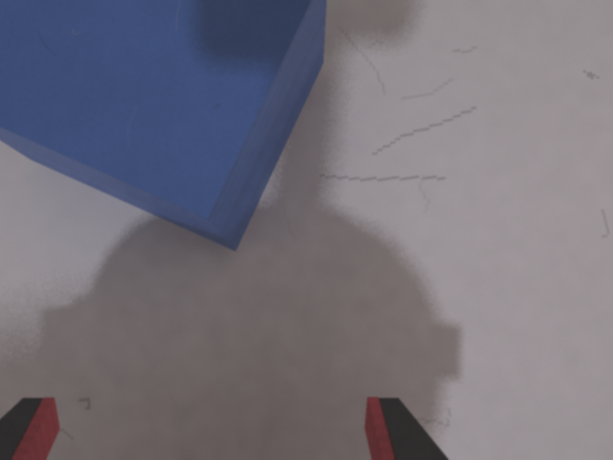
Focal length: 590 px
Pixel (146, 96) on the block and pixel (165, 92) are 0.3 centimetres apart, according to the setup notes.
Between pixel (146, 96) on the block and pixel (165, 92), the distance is 0.3 centimetres.
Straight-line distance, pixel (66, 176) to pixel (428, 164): 7.5 centimetres.
